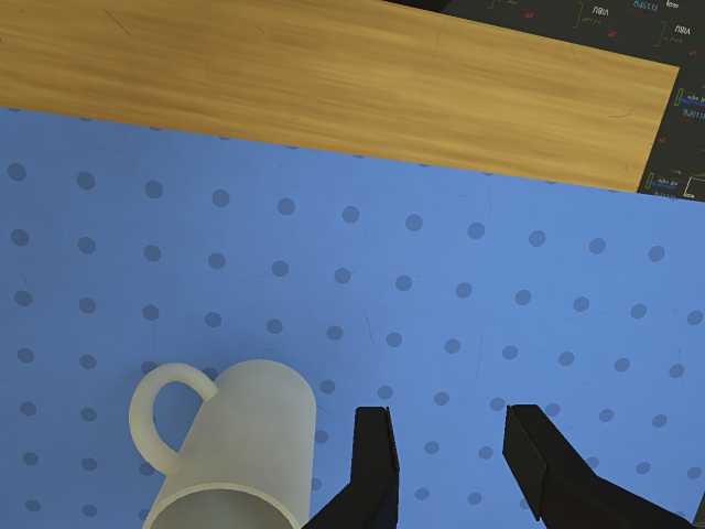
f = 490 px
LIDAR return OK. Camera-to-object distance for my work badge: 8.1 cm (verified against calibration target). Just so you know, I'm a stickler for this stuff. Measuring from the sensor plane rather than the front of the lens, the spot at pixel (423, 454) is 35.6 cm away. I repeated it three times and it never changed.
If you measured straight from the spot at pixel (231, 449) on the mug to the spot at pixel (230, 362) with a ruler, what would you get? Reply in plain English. 9.8 cm
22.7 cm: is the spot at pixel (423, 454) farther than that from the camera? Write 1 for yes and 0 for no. 1
